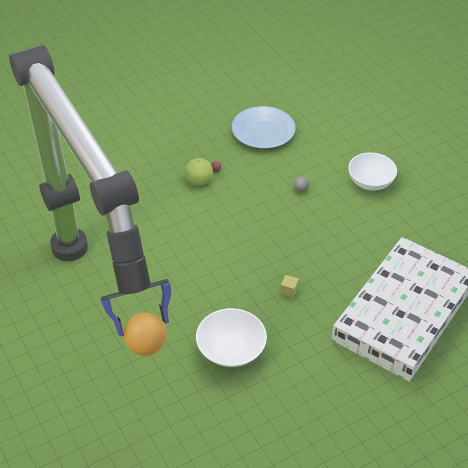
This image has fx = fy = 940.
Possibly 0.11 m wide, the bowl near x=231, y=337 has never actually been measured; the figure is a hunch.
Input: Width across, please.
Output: 0.15 m
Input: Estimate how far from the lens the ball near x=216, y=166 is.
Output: 2.42 m
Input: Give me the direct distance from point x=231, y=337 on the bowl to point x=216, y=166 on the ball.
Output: 0.53 m
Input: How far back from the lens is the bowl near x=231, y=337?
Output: 2.07 m
